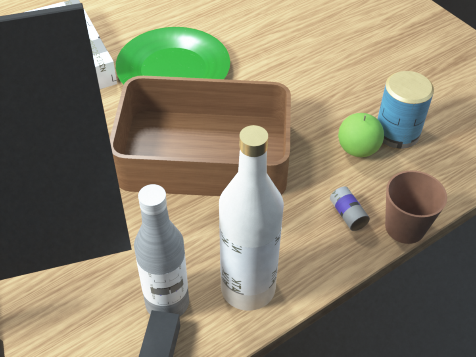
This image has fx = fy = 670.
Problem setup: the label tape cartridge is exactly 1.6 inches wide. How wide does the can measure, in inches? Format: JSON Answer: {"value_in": 2.8}
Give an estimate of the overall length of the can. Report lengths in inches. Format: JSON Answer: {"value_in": 5}
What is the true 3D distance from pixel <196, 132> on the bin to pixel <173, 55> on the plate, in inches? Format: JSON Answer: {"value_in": 8}
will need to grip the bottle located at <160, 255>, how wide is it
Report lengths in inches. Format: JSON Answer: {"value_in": 2.3}
